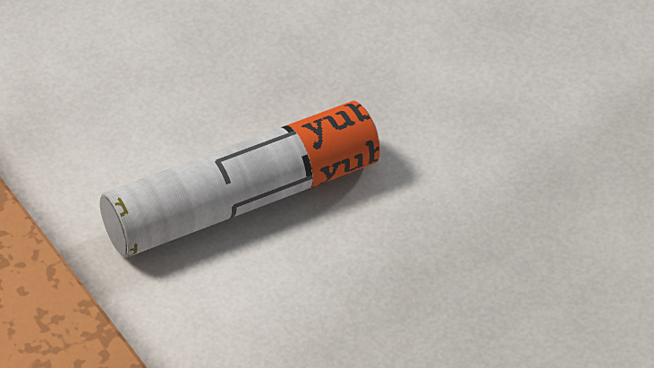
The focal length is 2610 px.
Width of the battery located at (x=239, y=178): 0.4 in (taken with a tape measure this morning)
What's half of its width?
0.2 in
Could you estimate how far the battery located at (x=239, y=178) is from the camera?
15.5 in
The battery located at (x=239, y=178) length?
1.8 in
